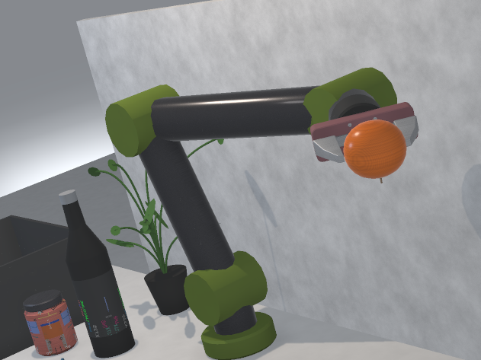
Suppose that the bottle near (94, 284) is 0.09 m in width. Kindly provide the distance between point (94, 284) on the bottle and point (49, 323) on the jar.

about 0.19 m

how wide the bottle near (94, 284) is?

0.09 m

